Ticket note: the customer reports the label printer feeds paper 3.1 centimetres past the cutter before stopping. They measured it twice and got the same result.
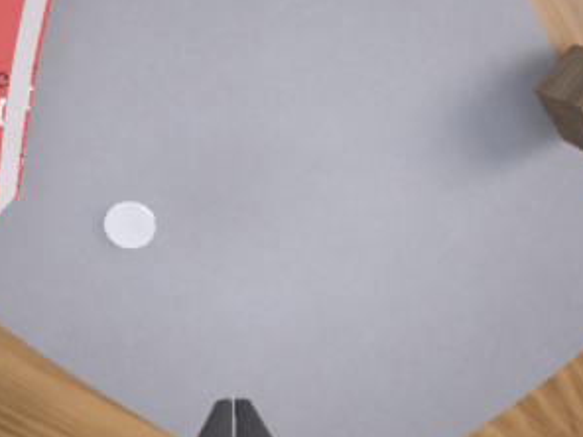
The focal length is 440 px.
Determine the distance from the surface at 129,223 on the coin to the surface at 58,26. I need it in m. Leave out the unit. 0.082
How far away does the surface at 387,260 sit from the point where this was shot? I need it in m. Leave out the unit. 0.199
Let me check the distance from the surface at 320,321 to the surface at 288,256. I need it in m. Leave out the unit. 0.041
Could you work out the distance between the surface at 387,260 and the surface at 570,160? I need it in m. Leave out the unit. 0.108
